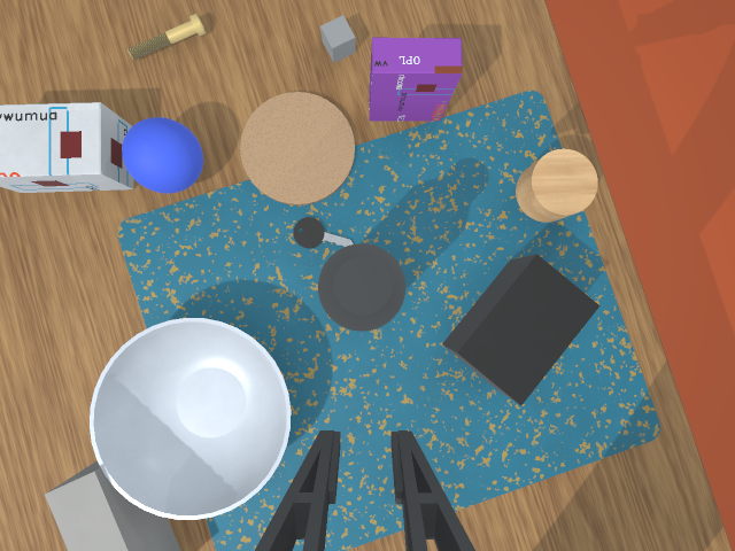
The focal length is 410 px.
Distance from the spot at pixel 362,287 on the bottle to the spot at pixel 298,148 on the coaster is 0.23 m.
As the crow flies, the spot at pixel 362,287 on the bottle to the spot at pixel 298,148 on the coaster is 0.23 m.
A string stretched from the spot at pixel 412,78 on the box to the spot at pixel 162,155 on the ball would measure 0.23 m.
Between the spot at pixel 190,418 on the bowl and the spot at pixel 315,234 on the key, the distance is 0.22 m.
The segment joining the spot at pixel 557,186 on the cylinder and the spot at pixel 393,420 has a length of 0.28 m.
